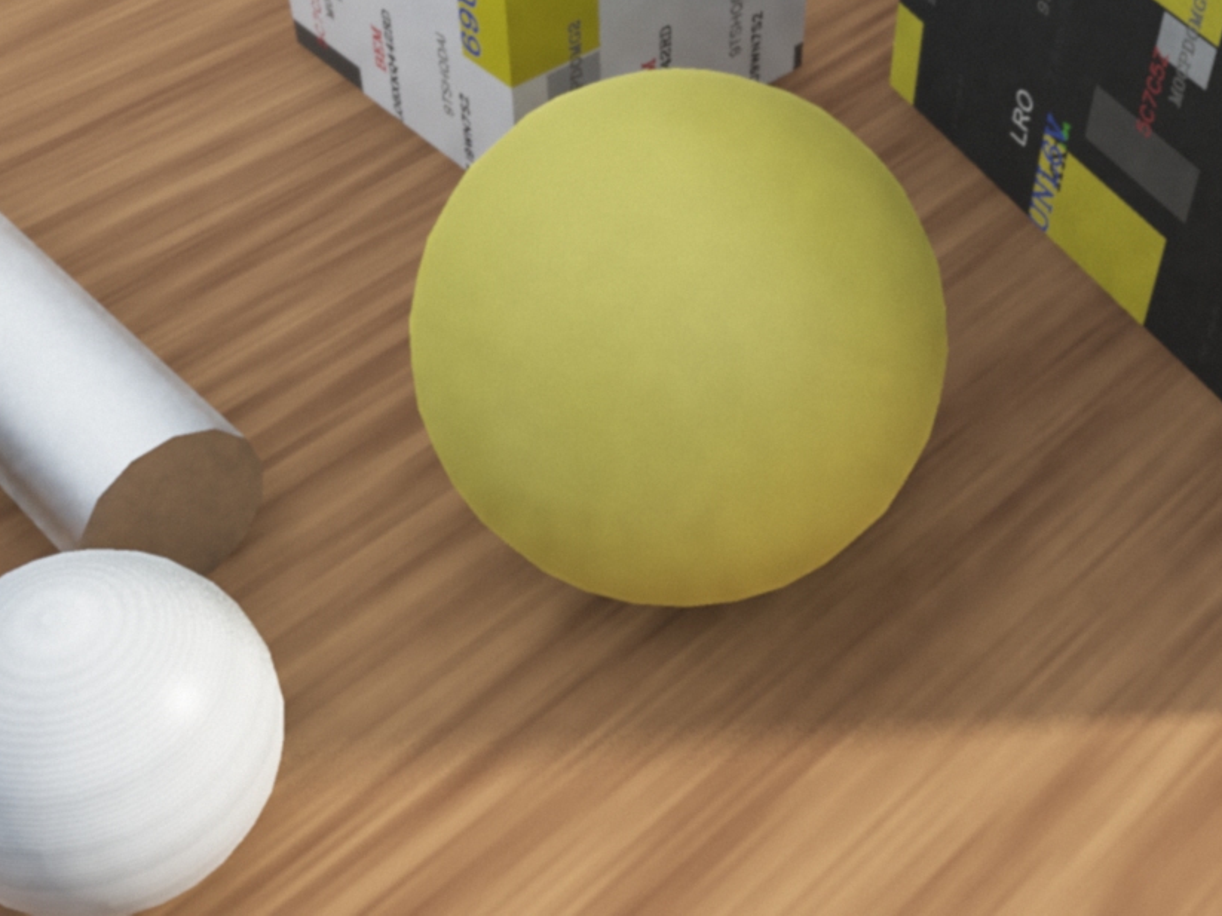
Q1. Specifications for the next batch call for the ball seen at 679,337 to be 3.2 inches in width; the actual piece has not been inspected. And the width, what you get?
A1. roughly 2.5 inches

